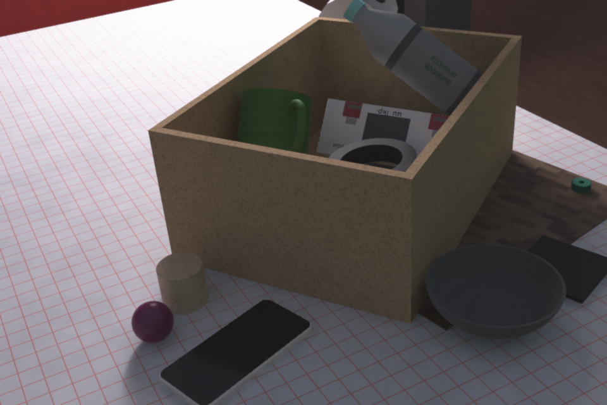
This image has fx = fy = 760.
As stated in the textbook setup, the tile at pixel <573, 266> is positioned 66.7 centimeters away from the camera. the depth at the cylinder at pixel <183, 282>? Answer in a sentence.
It's 63.8 centimeters away.
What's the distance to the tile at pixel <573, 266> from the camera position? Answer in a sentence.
The camera is 66.7 centimeters from the tile at pixel <573, 266>.
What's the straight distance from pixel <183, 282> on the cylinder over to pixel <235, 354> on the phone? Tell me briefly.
Straight line: 8.1 centimeters.
